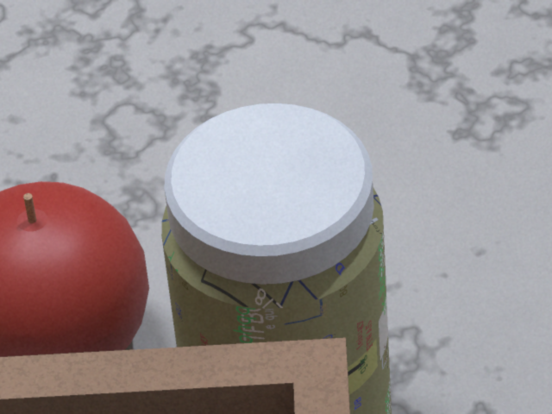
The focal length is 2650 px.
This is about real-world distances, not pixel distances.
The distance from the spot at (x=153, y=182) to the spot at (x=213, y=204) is 6 inches.
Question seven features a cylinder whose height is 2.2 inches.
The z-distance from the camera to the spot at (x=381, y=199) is 33 inches.
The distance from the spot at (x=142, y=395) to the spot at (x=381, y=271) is 4 inches.
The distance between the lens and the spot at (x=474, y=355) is 31 inches.
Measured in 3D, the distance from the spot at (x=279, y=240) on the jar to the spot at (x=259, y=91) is 8 inches.
